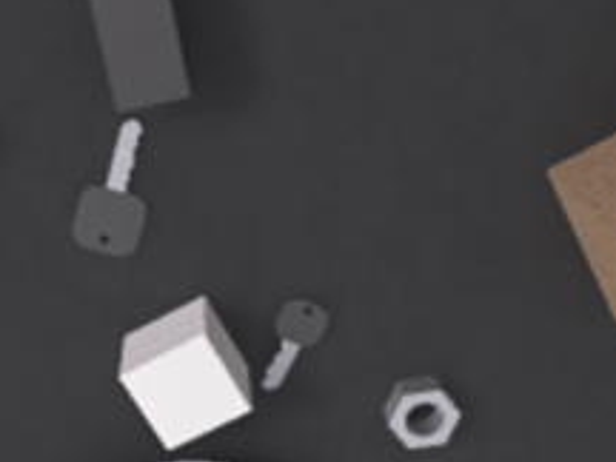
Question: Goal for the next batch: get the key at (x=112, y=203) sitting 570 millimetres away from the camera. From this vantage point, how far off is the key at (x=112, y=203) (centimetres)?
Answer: About 40.9 cm

